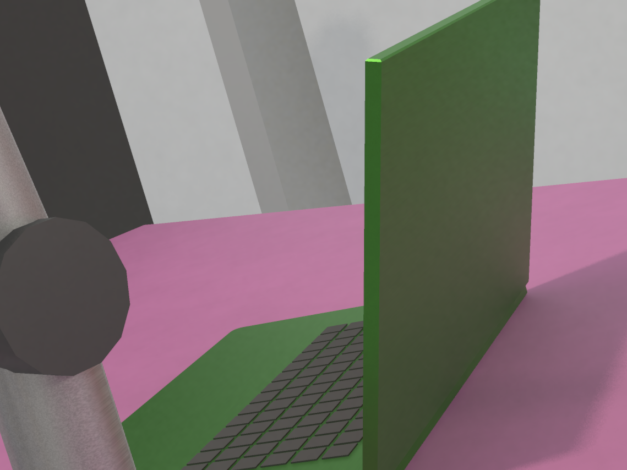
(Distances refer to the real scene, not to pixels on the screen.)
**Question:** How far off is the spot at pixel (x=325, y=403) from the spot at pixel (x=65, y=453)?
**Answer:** 253 millimeters

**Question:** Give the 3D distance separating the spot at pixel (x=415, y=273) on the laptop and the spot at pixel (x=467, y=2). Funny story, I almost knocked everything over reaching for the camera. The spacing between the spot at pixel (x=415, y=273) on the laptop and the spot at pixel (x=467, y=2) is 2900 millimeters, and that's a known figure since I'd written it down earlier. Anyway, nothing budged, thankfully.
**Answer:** 2900 millimeters

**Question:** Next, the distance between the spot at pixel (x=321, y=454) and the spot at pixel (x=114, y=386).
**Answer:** 359 millimeters

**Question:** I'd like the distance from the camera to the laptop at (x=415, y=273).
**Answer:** 751 millimeters

